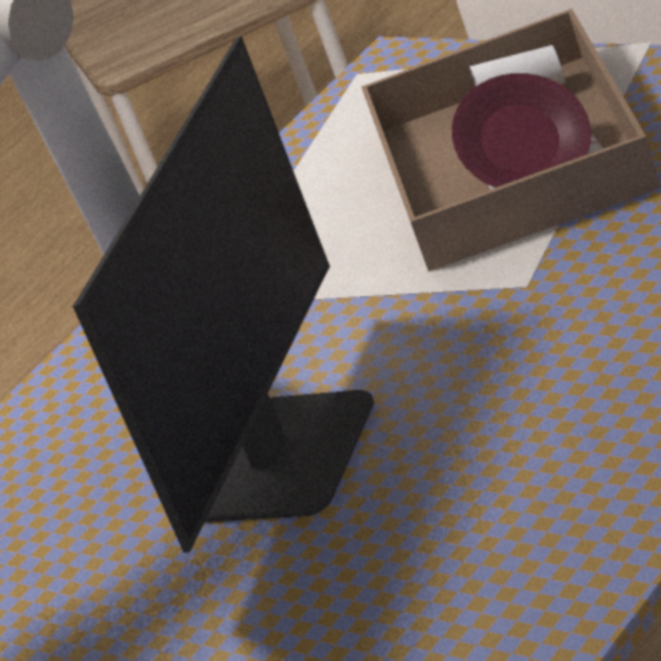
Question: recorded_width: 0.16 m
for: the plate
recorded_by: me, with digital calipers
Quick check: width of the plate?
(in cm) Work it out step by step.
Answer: True span ≈ 16.0 cm (your figure)
So the width is 16.0 cm.
